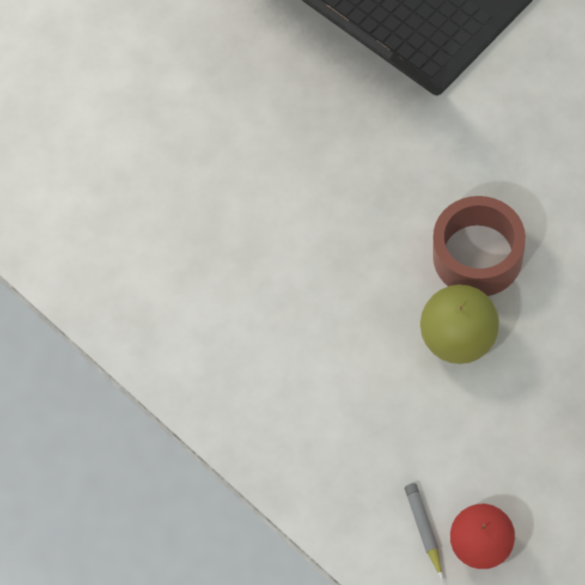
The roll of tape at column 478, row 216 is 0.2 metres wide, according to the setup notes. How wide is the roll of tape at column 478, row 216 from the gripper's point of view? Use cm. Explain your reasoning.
Actual size = 20.0 cm, as given
Answer: 20.0 cm
